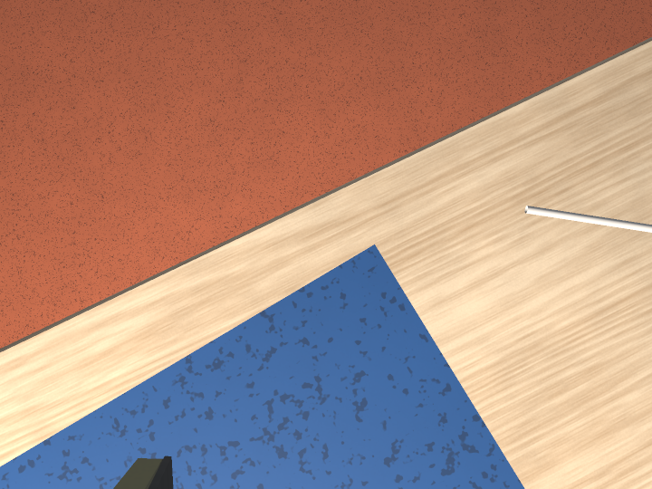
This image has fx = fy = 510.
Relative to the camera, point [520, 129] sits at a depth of 231 millimetres.
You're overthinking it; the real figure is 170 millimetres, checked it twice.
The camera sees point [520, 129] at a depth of 170 millimetres.
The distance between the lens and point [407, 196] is 167 millimetres.
